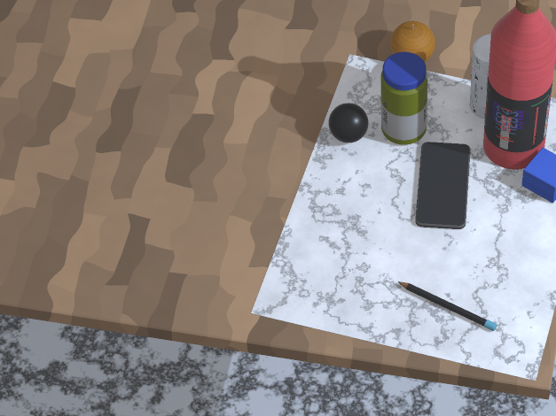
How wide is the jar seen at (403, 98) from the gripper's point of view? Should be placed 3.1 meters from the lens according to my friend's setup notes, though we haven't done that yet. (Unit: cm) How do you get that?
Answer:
Distance ≈ 235.2 cm
Endpoints: (381, 98), (426, 98)
Size in the image = 426 - 381 = 45 px
Focal length ≈ 1700 px
Real size = distance × size in the image / focal length = 235.2 × 45 / 1700 = 6.2 cm
